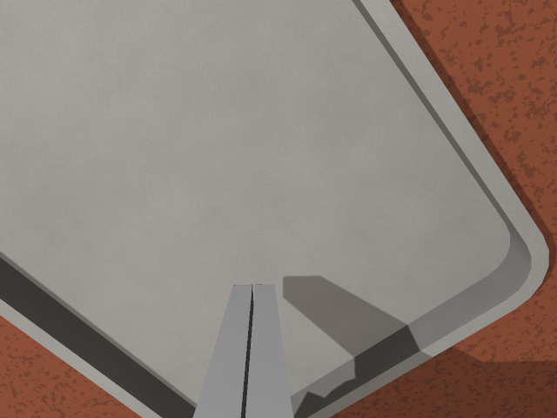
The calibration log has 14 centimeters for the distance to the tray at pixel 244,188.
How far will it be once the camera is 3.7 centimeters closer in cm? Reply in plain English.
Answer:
That comes to 10.3 centimeters.
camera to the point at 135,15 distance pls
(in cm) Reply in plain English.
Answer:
11.8 centimeters.
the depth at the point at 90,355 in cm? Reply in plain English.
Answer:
The camera is 15.4 centimeters from the point at 90,355.
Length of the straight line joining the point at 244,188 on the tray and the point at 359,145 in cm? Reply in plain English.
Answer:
It comes to 3.6 centimeters.
